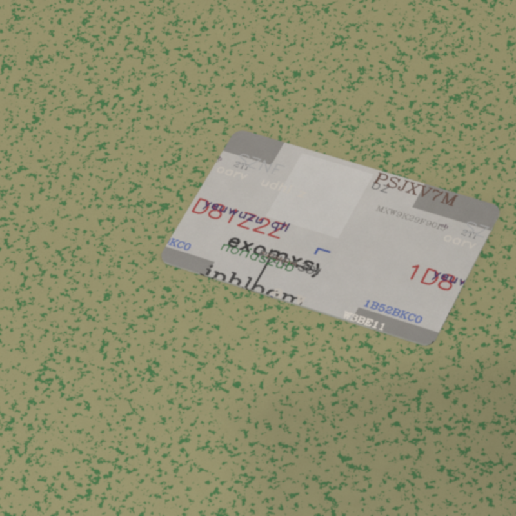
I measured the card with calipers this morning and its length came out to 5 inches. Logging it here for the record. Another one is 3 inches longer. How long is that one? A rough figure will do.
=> It works out to 8 inches.
